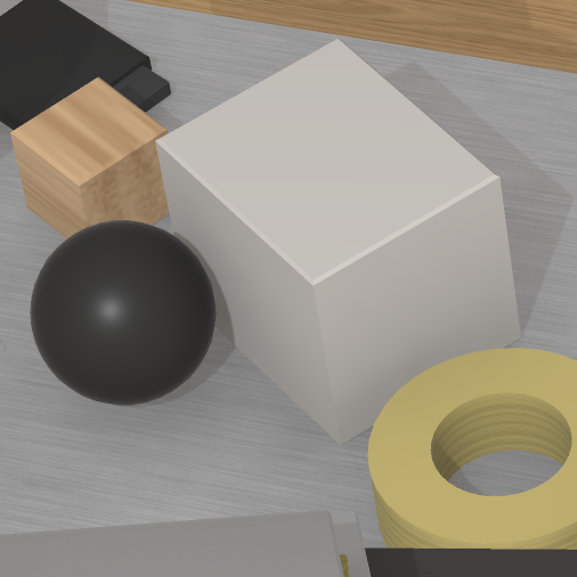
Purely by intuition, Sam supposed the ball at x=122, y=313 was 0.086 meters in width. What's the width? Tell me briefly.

The physical width of the ball at x=122, y=313 comes out to 0.042 meters.

